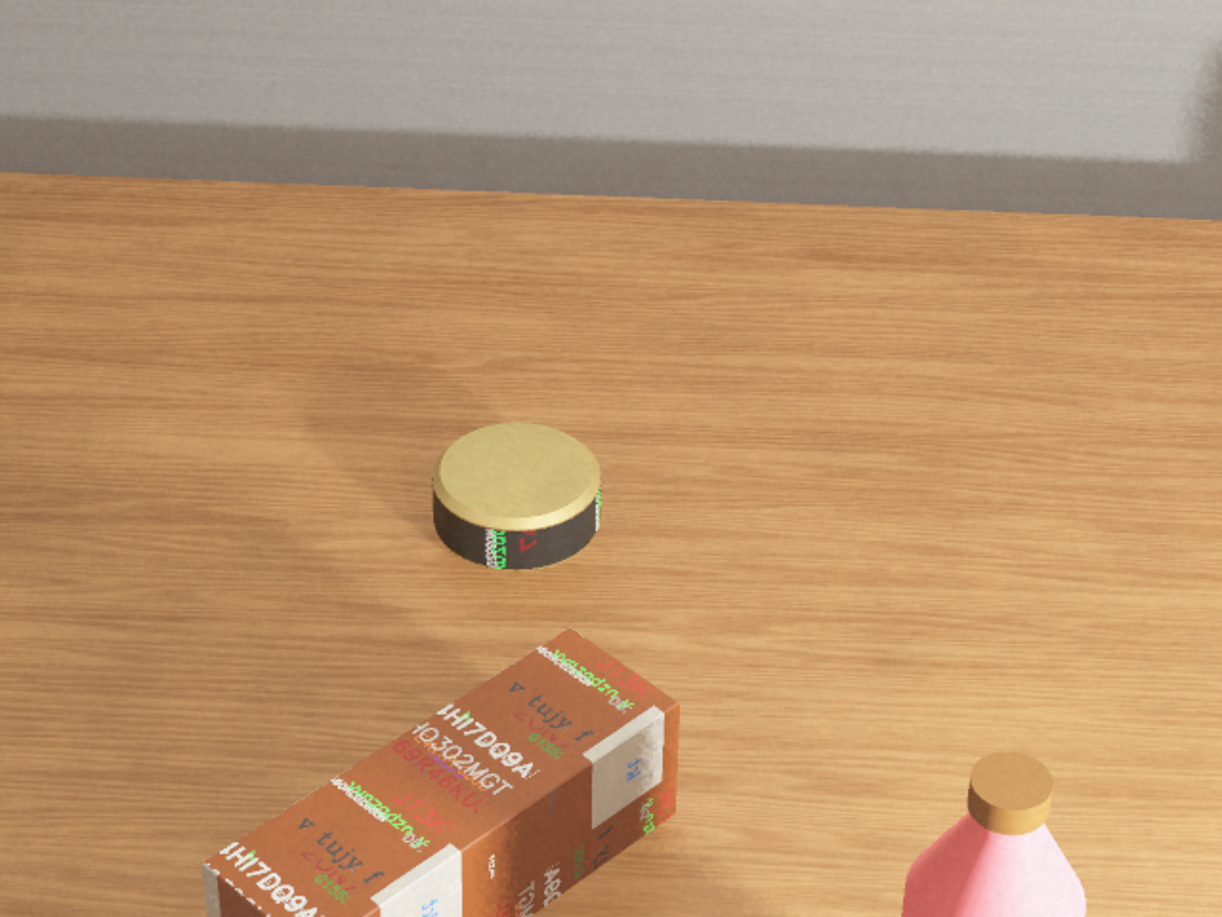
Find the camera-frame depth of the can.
141 cm
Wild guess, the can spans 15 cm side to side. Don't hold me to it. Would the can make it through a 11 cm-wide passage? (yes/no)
yes
